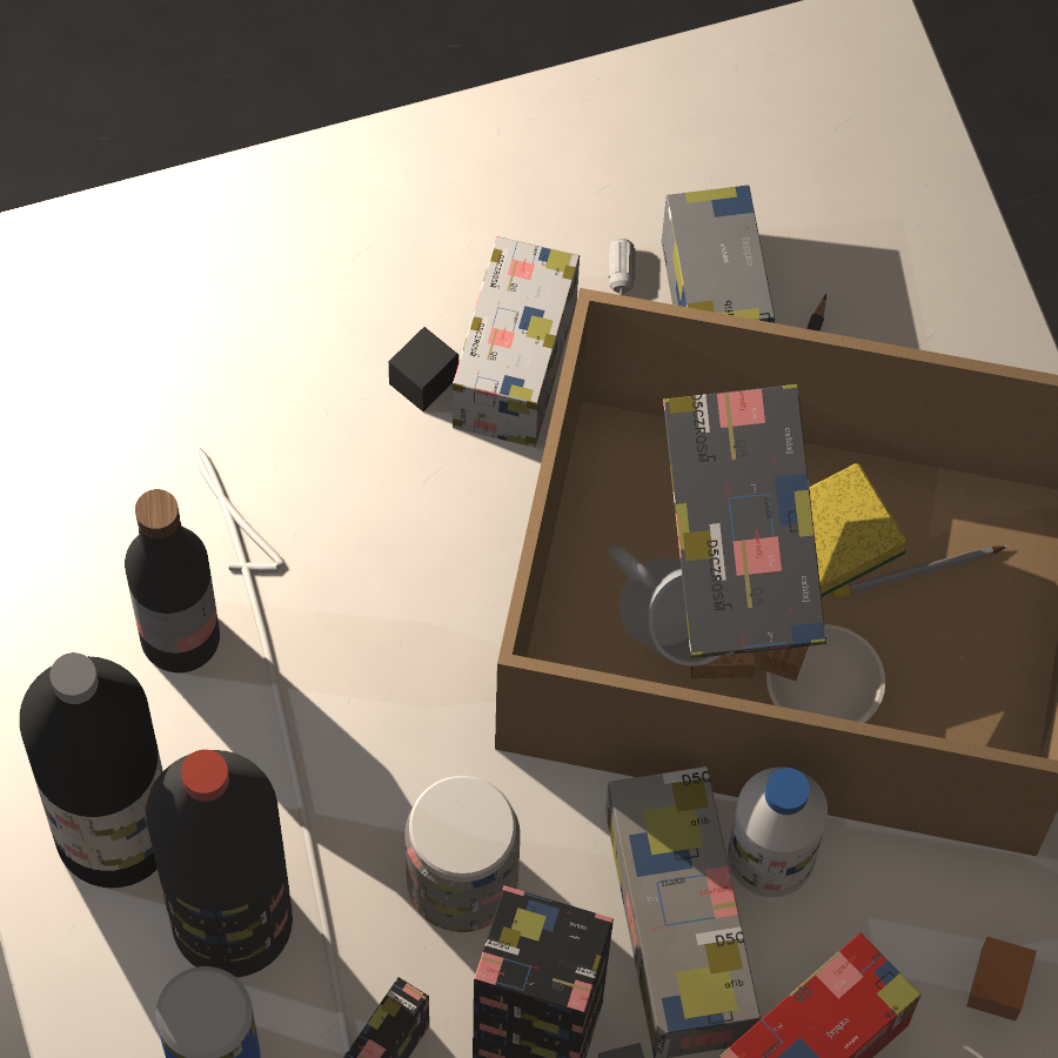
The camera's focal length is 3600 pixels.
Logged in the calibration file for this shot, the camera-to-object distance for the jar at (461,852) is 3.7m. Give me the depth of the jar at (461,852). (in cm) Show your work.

Distance from the camera ~ 370.0 cm (as stated)
So the depth is 370.0 cm.
